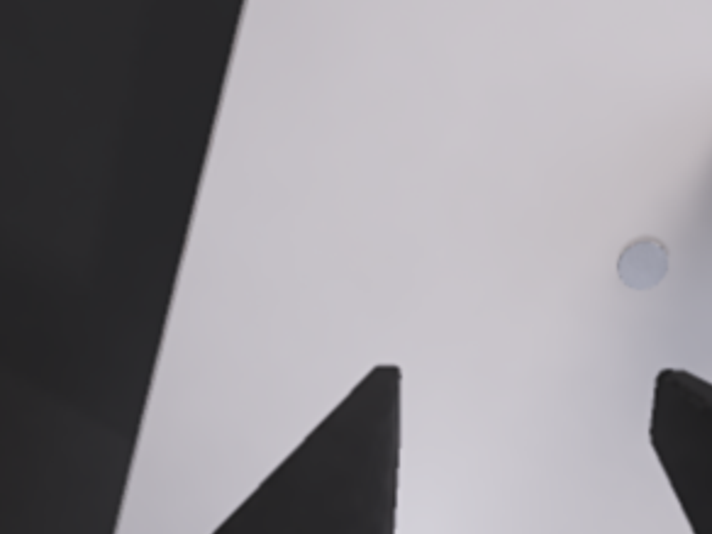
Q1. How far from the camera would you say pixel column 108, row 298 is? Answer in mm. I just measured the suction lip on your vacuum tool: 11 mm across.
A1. 962 mm

